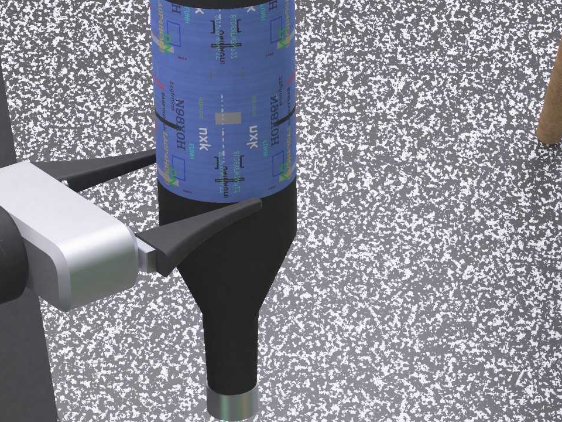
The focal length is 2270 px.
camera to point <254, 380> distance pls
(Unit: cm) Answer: Relative to the camera, point <254, 380> sits at a depth of 129 cm.
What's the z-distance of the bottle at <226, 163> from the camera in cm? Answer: The depth of the bottle at <226, 163> is 119.2 cm.
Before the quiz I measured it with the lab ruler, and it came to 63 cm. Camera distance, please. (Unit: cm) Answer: The scene depth at the bottle at <226, 163> is 63 cm.
